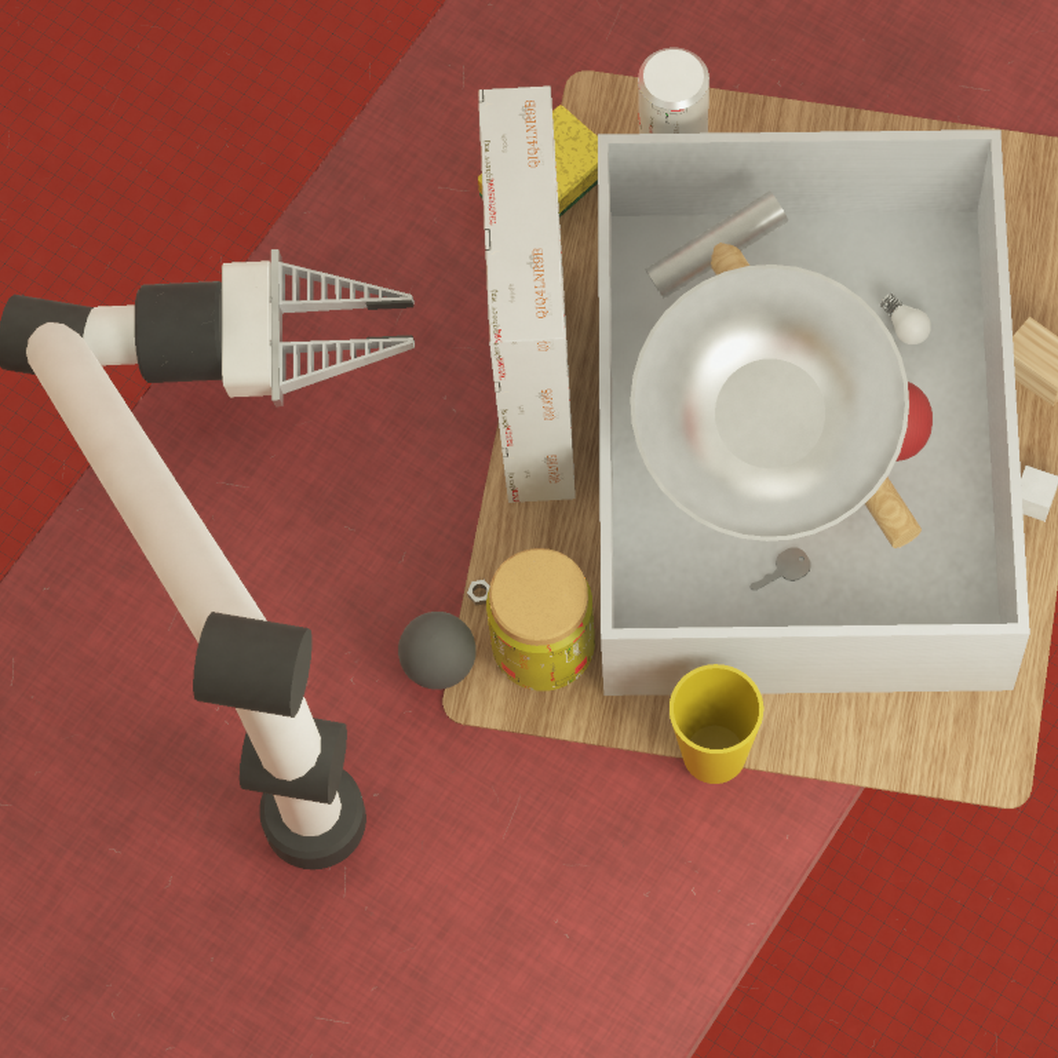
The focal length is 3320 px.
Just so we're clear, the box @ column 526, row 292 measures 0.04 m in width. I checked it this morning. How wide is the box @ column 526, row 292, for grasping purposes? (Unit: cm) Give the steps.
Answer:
Physical size = 4.0 cm (your figure)
Answer: 4.0 cm
